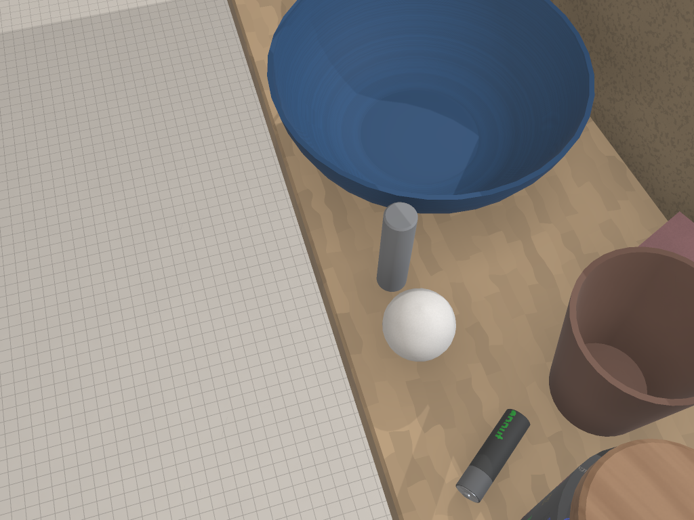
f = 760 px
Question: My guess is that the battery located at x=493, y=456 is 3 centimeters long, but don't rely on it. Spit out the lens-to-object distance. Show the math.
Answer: Actual span ~ 5.1 cm
Edges: (465, 496), (521, 413)
Apparent span = sqrt((521 - 465)**2 + (496 - 413)**2) = 100 px
Depth = focal length * actual span / apparent span = 760 * 5.1 / 100 = 38.8 cm
